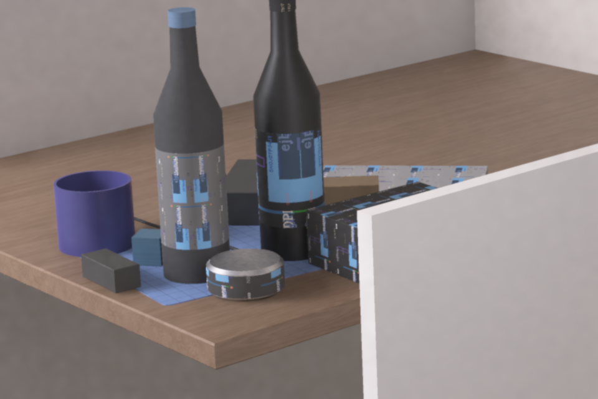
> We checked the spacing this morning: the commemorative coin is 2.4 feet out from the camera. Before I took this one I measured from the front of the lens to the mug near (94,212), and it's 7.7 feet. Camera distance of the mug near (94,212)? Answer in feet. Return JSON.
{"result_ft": 7.7}
